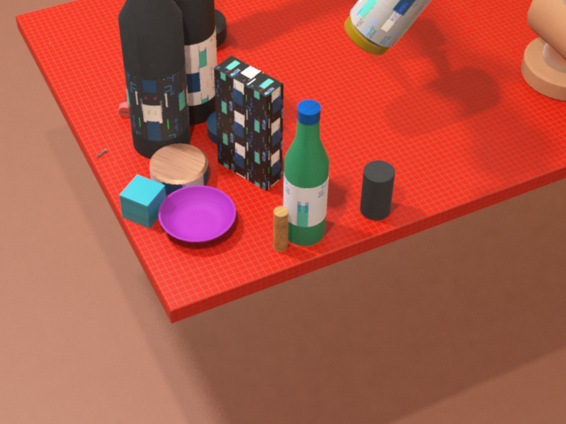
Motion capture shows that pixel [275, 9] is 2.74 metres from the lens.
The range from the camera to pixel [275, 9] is 2.74 metres.
